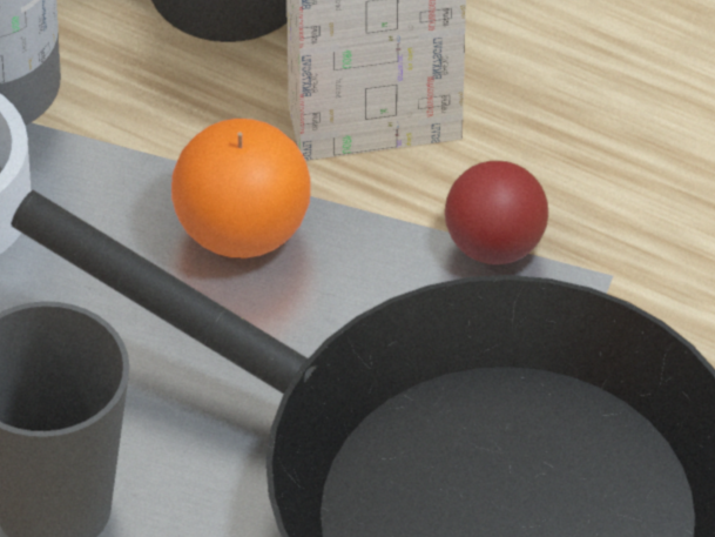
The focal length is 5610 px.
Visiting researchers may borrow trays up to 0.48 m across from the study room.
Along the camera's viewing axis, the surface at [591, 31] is 3 m out.
